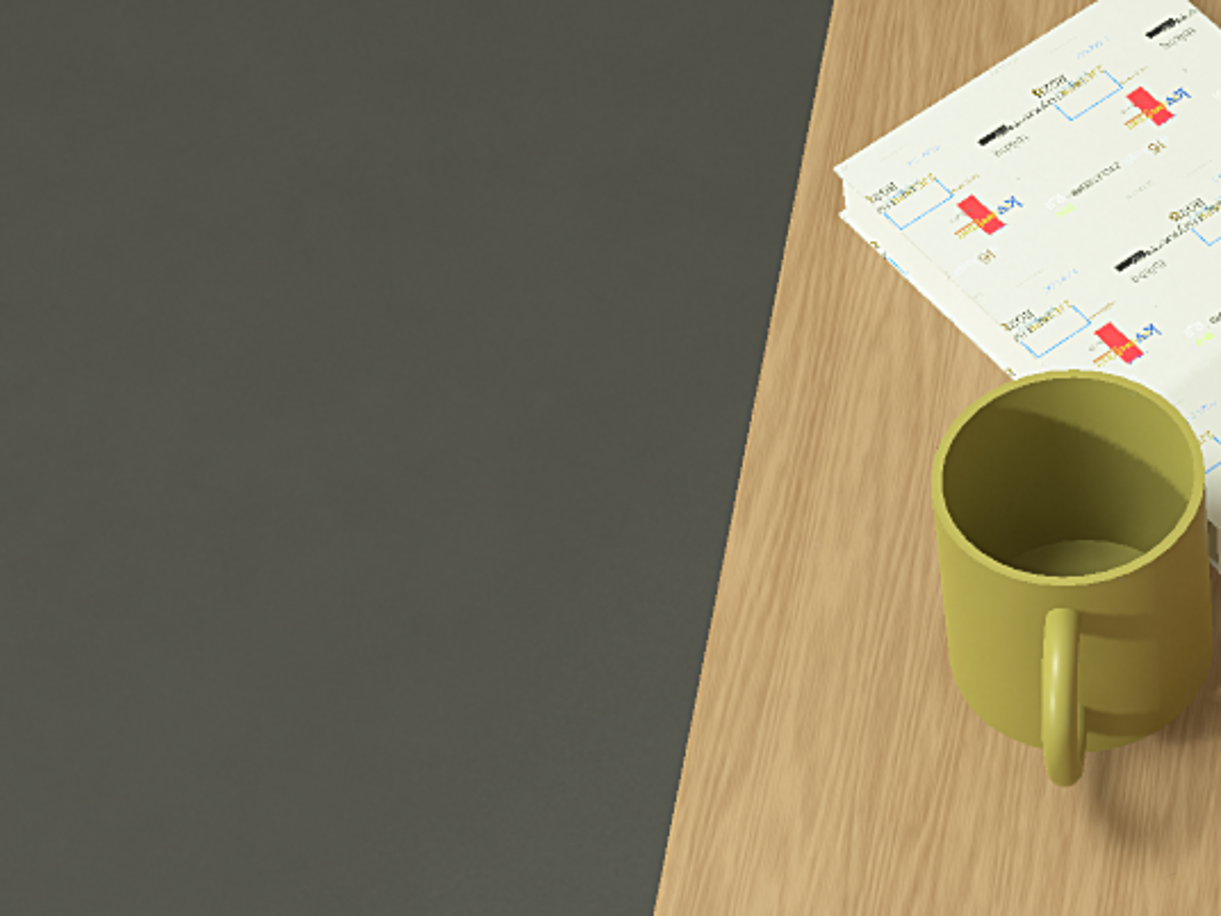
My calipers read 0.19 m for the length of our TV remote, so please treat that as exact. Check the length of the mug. Approximately 0.11 m.
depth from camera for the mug Approximately 1.85 m.
